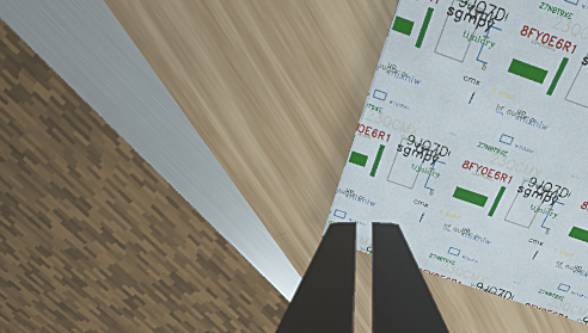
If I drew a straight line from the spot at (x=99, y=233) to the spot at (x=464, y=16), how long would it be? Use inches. 59.4 inches
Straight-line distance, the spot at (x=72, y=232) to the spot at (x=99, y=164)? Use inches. 11.5 inches
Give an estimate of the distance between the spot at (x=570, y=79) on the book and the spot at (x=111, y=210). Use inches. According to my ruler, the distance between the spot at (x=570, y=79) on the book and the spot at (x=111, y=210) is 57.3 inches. 57.3 inches
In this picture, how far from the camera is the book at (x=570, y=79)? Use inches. 4.8 inches
